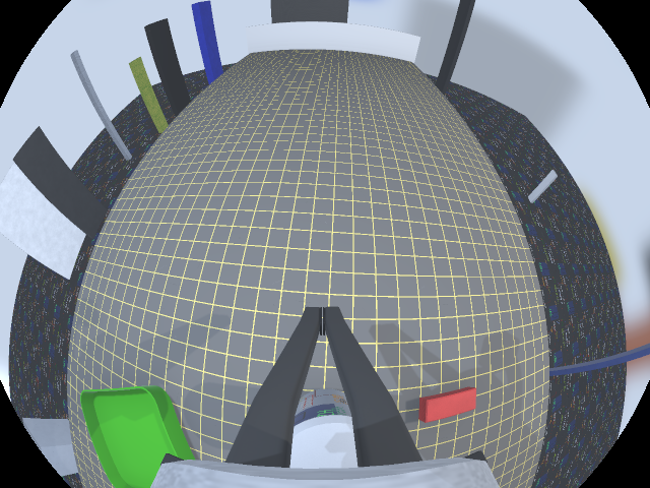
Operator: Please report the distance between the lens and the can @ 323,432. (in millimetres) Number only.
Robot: 94
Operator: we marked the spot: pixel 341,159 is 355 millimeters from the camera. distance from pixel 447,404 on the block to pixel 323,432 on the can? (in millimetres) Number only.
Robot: 166
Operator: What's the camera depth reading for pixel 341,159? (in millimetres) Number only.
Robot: 355
